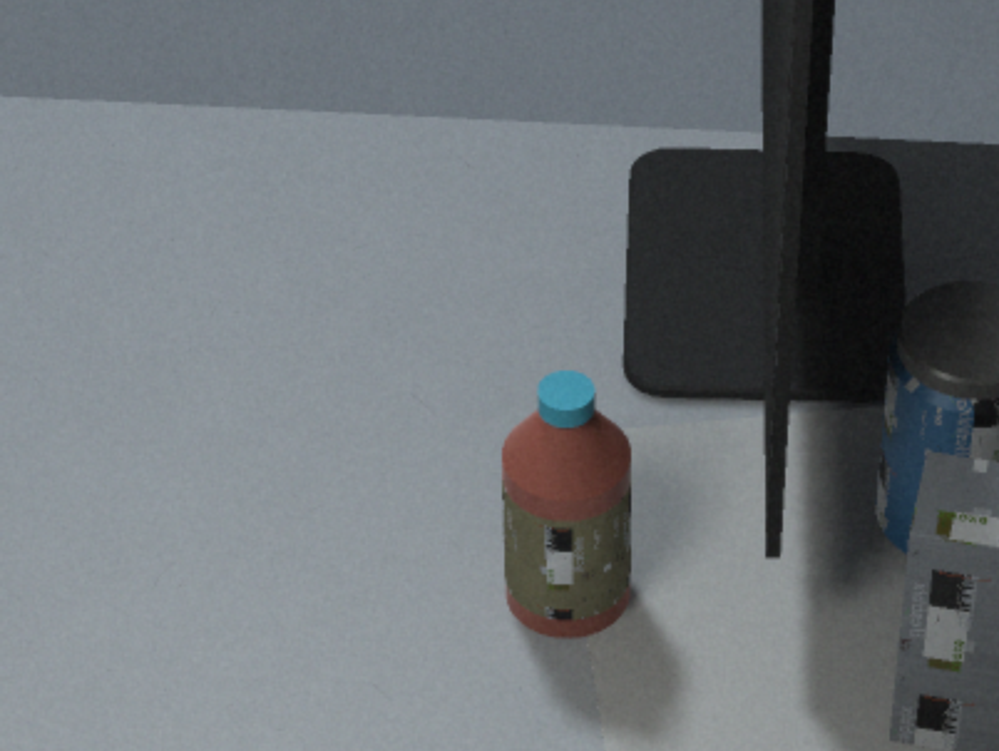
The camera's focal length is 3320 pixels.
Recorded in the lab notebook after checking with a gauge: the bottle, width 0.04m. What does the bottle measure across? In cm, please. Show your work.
Real span = 4.0 cm (from the question)
No estimate is needed, so the answer is 4.0 cm.
